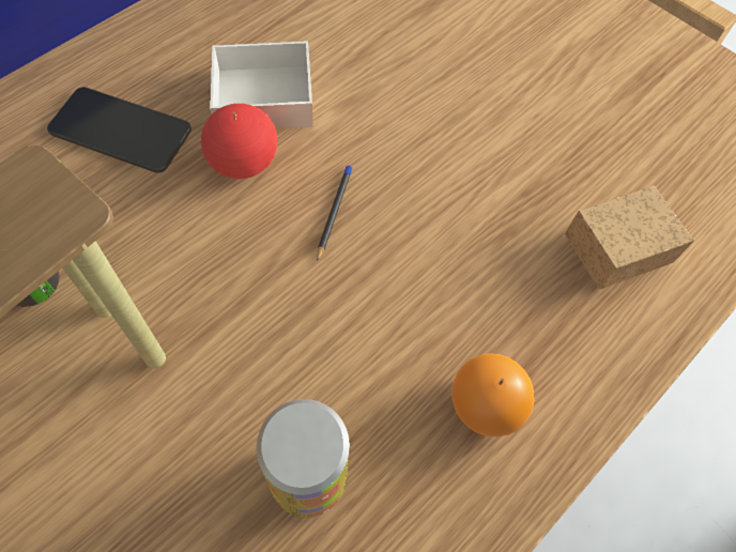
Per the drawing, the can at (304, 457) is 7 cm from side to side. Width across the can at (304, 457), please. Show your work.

Actual size ≈ 7.0 cm (your figure)
No estimate is needed, so the answer is 7.0 cm.
